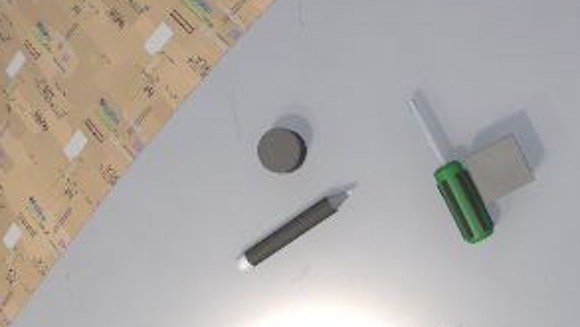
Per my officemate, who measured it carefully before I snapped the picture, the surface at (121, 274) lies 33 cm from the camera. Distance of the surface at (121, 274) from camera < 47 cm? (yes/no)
Yes
